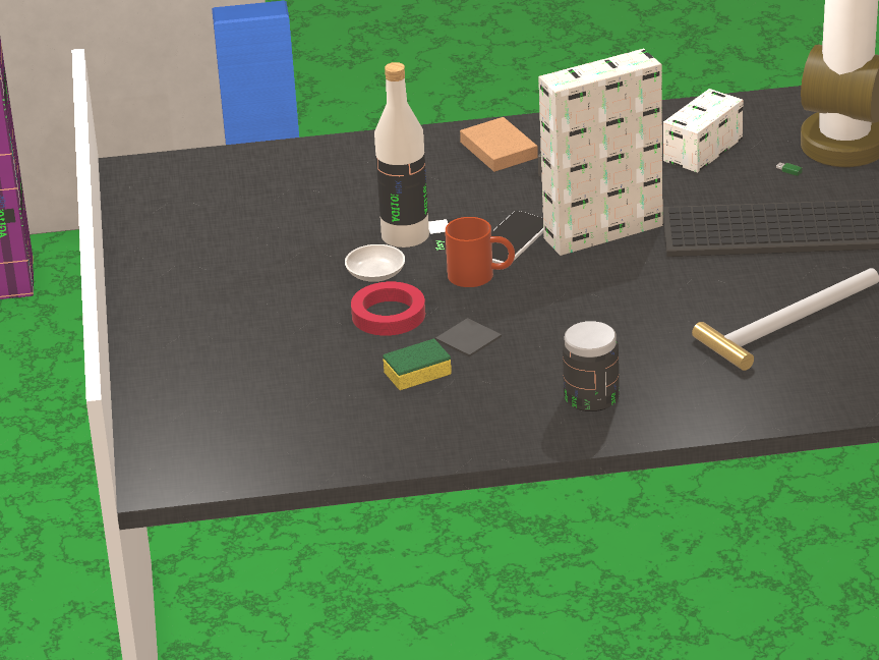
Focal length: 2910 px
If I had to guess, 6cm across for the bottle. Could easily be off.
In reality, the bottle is 7cm wide.
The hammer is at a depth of 432cm.
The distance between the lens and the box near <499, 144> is 478cm.
